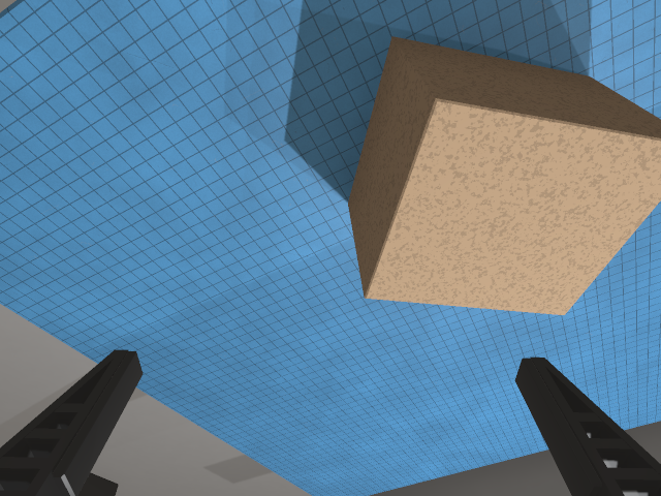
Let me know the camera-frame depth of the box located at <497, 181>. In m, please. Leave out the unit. 0.178
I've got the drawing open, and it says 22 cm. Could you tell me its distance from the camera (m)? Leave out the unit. 0.22
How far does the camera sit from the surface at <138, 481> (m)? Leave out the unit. 2.773
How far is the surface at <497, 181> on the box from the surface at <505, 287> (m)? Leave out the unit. 0.088
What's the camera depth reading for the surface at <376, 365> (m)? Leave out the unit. 0.526
